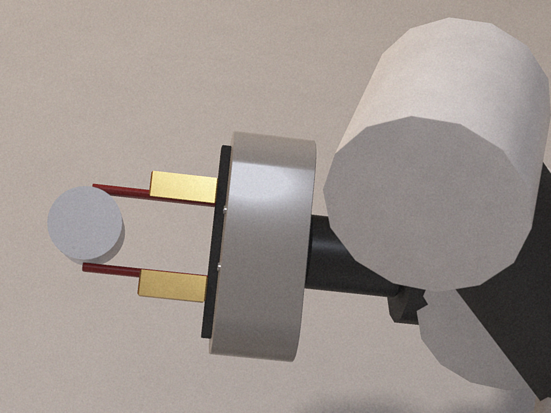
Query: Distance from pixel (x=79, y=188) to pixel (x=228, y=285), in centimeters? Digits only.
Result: 10
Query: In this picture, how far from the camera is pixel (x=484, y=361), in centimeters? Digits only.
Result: 64
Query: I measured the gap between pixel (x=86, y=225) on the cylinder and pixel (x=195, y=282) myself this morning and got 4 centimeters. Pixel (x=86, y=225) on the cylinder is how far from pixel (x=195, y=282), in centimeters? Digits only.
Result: 4
